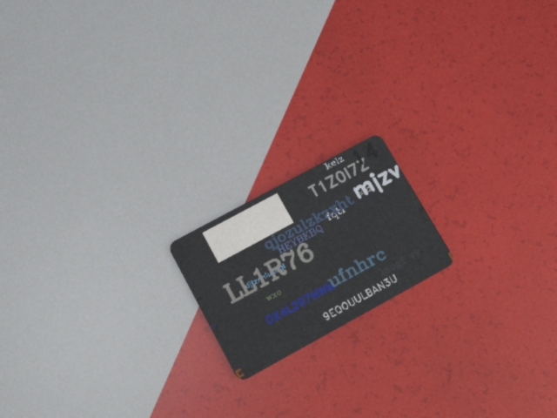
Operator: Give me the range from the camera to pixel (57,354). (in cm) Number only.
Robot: 29.2
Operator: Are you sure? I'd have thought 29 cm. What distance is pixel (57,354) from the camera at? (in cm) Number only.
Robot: 29.2
